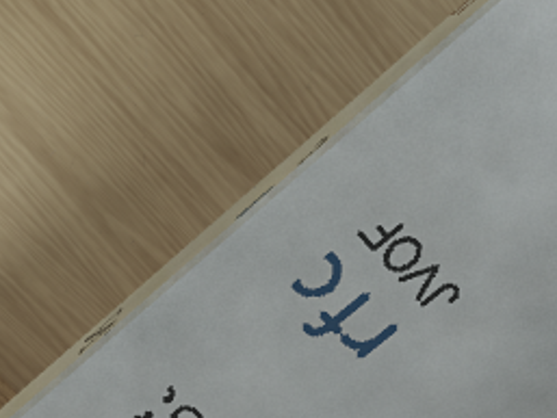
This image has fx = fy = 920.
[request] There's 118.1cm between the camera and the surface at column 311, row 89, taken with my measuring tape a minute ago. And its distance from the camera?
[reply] 118.1cm.
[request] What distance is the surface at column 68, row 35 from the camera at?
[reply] 115.3cm.
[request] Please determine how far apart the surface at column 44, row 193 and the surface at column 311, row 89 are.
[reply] 37.2cm.
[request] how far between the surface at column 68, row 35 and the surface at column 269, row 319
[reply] 88.9cm.
